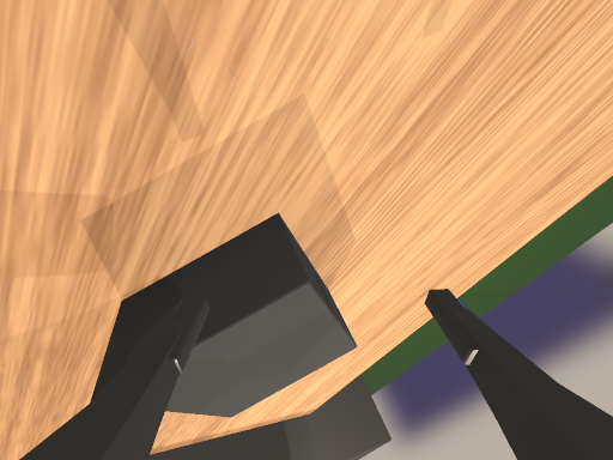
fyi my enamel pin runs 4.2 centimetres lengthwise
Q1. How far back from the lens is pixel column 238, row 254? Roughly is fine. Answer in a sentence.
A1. The distance between the lens and pixel column 238, row 254 is 14 centimetres.

